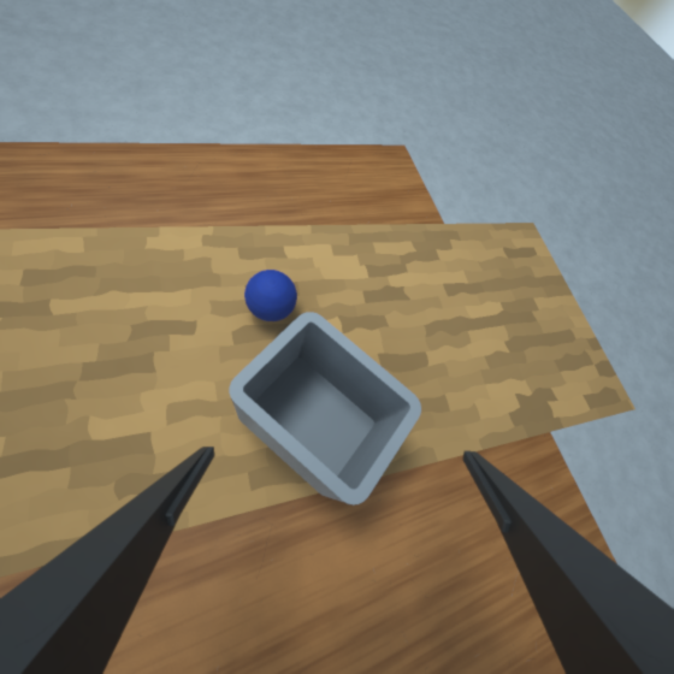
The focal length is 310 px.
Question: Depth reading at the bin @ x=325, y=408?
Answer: about 235 mm

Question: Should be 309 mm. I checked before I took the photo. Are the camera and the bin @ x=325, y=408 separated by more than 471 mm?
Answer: no

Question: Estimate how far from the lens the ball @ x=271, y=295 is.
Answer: about 294 mm

